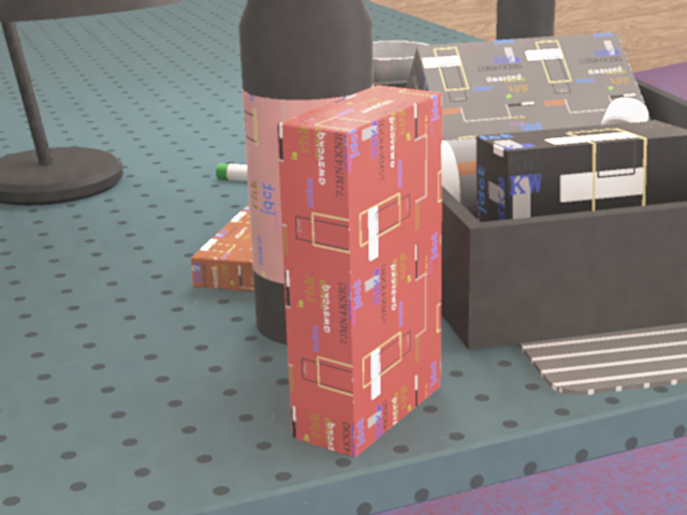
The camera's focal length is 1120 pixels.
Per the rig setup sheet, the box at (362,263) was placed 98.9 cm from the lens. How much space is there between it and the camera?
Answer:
98.9 cm.
